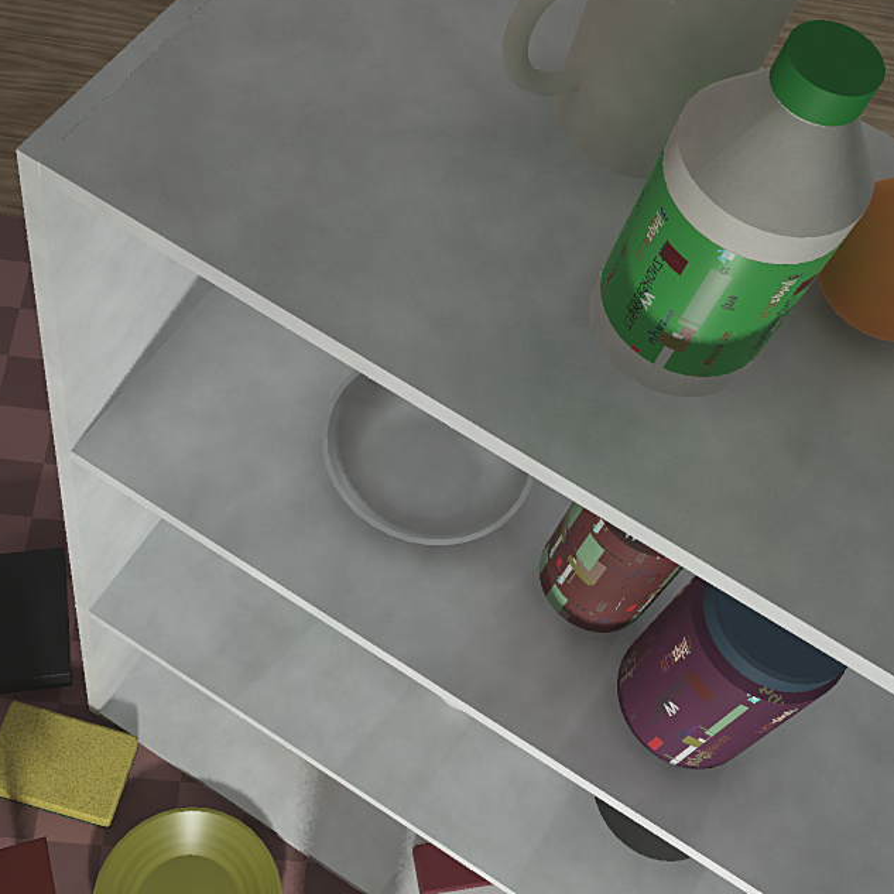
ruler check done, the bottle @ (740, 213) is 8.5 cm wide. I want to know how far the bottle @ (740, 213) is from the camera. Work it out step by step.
Physical size = 8.5 cm (as stated)
Edges: (664, 145), (824, 264)
Size in pixels = sqrt((824 - 664)**2 + (264 - 145)**2) = 199 px
Focal length ~ 1330 px
Depth = focal length * physical size / size in pixels = 1330 * 8.5 / 199 = 56.8 cm
